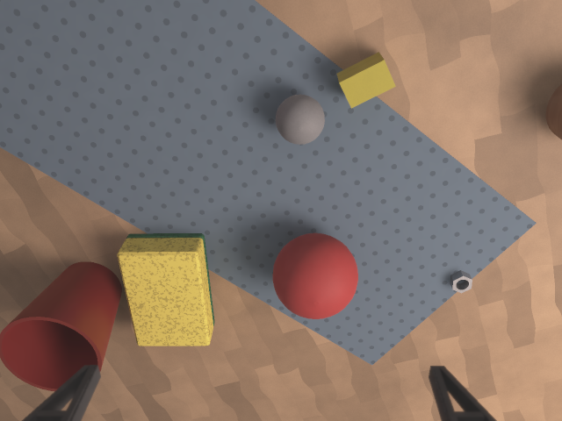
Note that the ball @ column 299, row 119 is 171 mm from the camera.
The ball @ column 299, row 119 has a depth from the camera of 171 mm.
